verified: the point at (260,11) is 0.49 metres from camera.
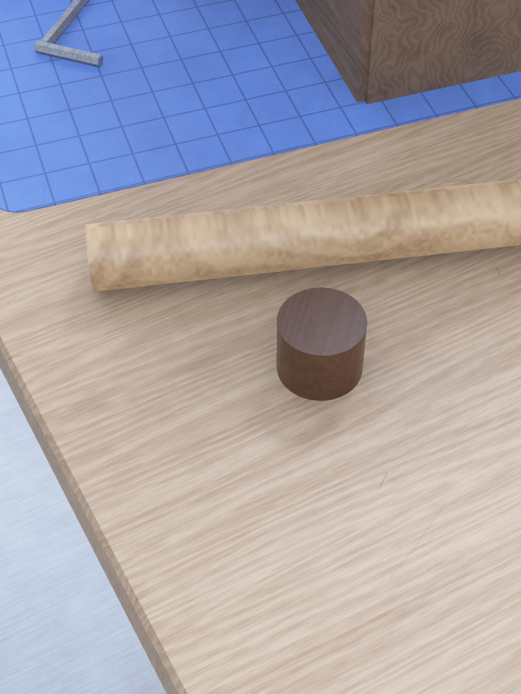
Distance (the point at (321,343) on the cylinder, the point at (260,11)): 0.207 metres.
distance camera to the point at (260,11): 0.49 metres.
